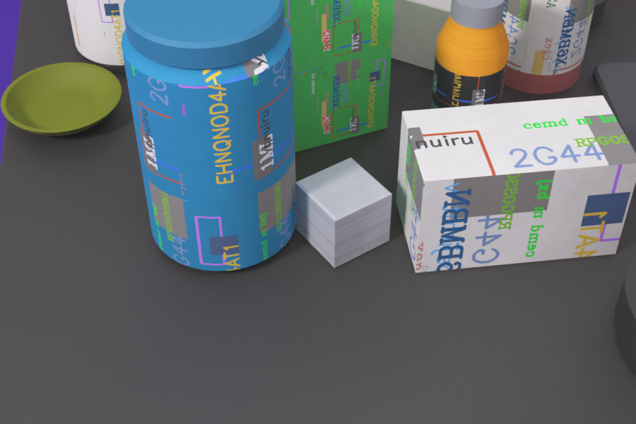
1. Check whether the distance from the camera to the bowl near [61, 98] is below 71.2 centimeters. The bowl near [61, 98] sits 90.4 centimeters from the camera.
no
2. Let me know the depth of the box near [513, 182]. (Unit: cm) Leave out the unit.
69.7
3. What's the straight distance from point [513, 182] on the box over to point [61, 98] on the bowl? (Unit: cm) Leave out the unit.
43.3
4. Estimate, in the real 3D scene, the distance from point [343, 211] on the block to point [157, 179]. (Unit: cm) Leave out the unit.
13.5
